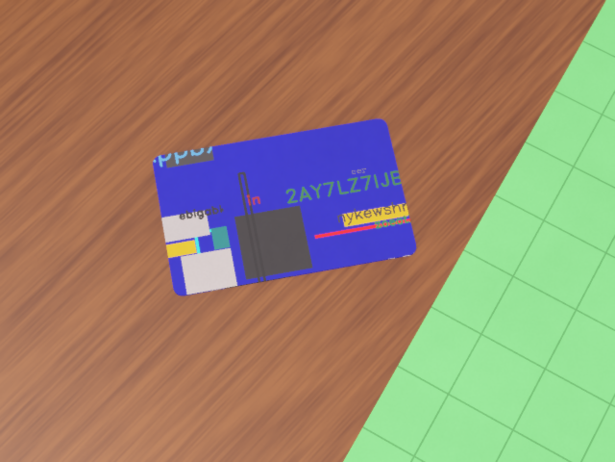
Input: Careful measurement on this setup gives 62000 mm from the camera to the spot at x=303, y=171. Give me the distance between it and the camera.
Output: I think there's been a mix-up: it looks like 464 mm, not 62000 mm.
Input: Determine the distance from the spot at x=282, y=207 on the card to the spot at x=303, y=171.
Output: 16 mm.
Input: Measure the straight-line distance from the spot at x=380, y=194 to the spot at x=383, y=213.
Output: 7 mm.
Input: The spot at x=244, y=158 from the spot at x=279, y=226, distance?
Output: 29 mm.
